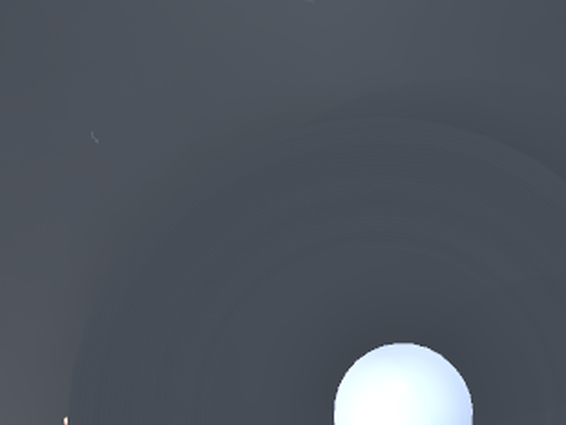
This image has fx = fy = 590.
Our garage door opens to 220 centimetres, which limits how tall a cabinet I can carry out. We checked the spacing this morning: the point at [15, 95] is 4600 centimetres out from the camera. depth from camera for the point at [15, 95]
That 4600 centimetres doesn't fit this picture. I'd estimate 29.7 centimetres.
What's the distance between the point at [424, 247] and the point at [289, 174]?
6.9 centimetres
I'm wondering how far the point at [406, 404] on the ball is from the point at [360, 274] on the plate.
7.4 centimetres
